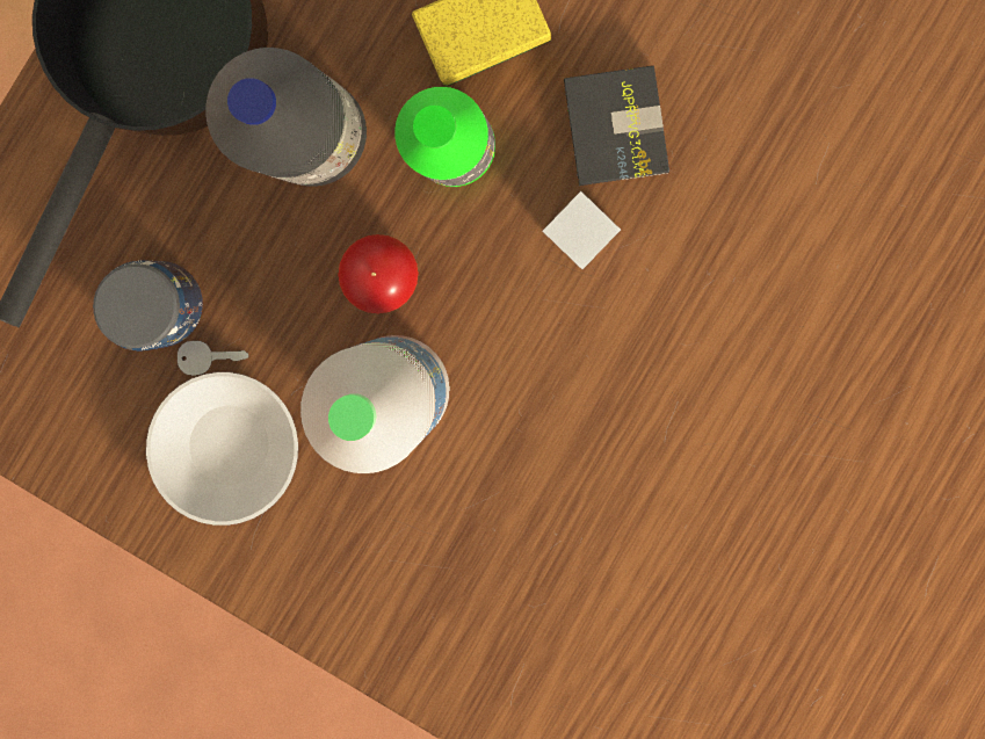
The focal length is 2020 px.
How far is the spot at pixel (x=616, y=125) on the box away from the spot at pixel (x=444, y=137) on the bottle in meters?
It's about 0.23 meters.
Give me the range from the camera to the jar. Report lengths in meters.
The jar sits about 1.54 meters away.
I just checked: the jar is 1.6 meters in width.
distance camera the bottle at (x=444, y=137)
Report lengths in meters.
It's 1.43 meters away.
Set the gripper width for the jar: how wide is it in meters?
I think there's been a mix-up: it looks like 0.07 meters, not 1.6 meters.
